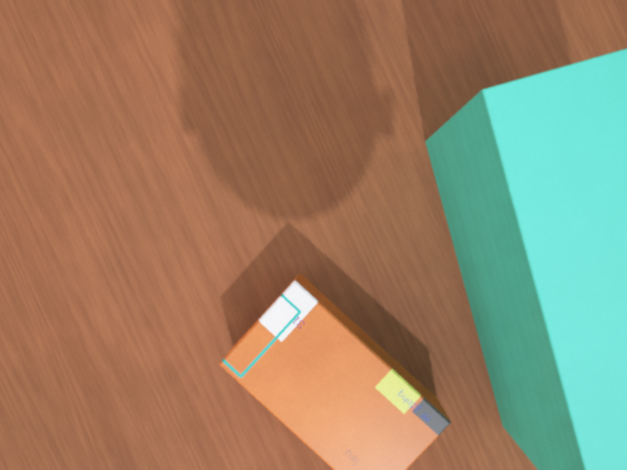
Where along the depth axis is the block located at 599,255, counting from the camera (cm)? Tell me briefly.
Depth: 14.4 cm.
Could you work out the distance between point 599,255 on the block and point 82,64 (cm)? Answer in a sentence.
That's roughly 23.1 cm.
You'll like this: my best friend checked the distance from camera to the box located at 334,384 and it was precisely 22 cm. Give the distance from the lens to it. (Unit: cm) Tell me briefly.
Depth: 22 cm.
